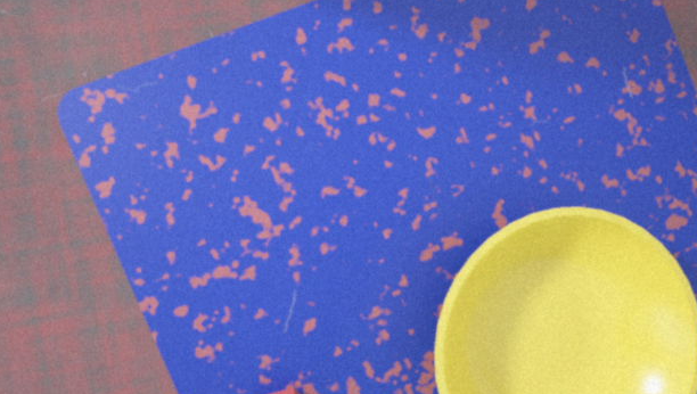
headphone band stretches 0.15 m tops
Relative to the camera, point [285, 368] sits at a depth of 0.18 m.
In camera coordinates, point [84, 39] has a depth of 0.17 m.
